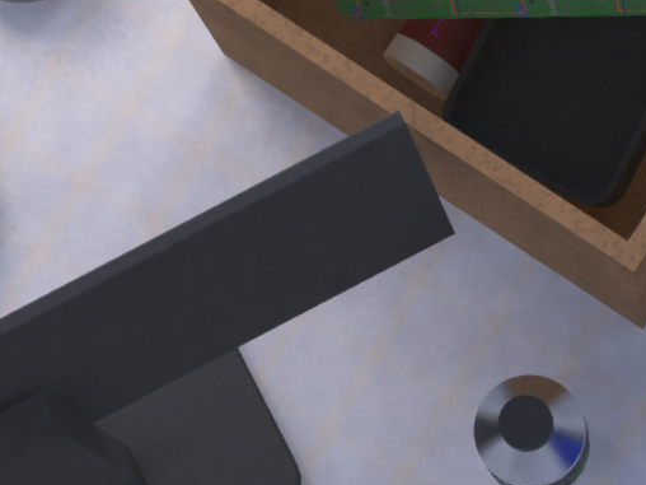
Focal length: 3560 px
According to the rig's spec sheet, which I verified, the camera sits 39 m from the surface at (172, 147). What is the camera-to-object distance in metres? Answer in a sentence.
39 m can't be right. It looks like about 2.12 m.
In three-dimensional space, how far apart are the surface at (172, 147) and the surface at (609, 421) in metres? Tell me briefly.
Somewhere around 0.31 m.
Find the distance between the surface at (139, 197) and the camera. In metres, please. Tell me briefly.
Estimated at 2.12 m.
